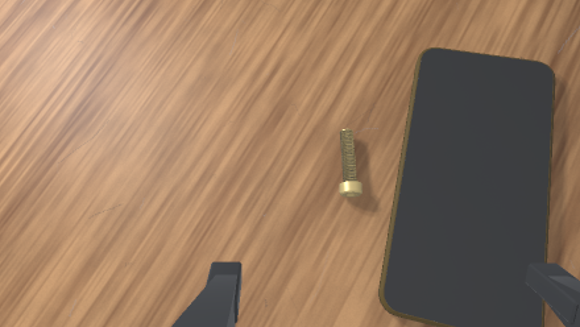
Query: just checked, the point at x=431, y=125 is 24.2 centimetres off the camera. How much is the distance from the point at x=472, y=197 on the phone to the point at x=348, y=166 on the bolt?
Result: roughly 6.7 centimetres
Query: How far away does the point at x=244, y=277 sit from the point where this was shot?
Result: roughly 22.9 centimetres
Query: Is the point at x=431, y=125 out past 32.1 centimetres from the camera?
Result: no
